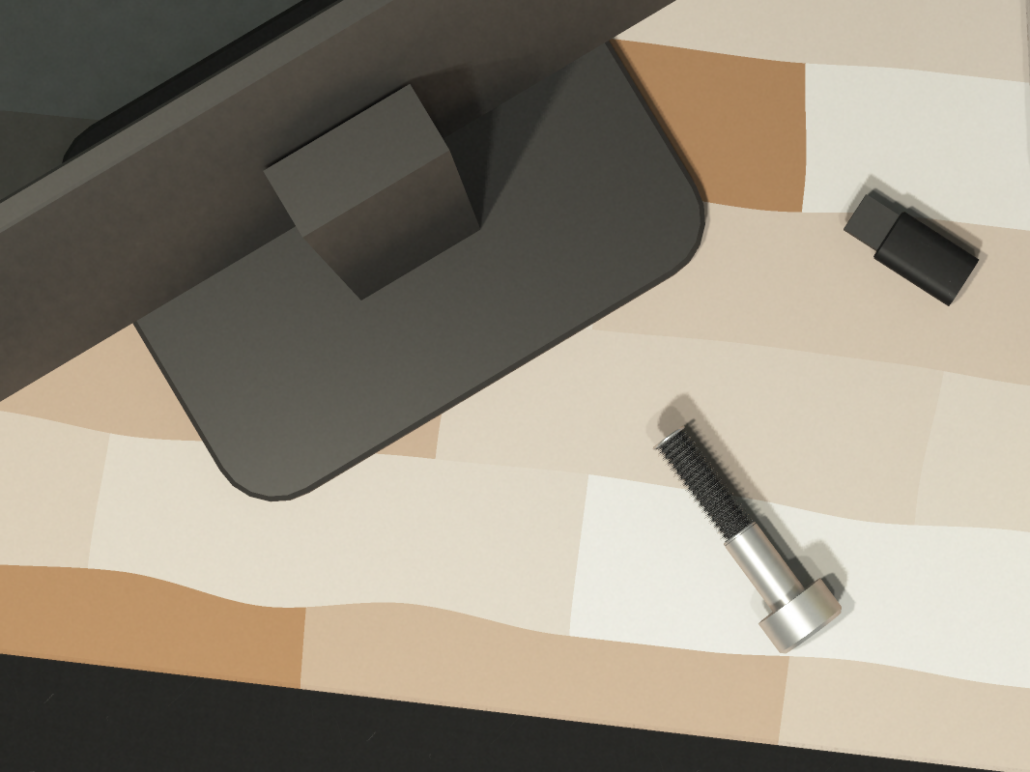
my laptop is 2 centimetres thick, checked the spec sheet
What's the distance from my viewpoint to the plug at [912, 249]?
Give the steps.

Actual size ≈ 2.2 cm
Opposite edges: (894, 270), (924, 224)
Size in the image = √((924 − 894)² + (270 − 224)²) = 55 px
Focal length ≈ 3620 px
Depth = focal length × actual size / size in the image = 3620 × 2.2 / 55 = 144.8 cm
